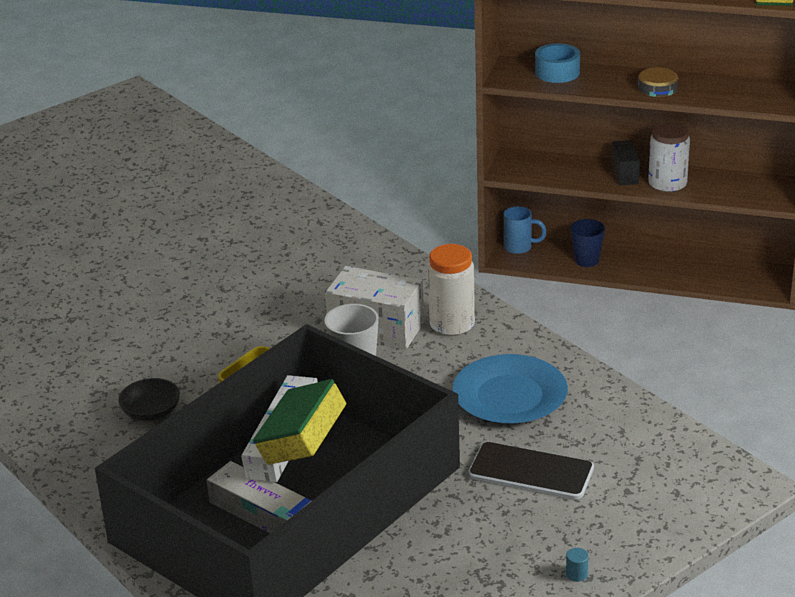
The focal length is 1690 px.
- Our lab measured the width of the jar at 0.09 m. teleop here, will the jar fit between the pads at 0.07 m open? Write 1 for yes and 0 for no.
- 0
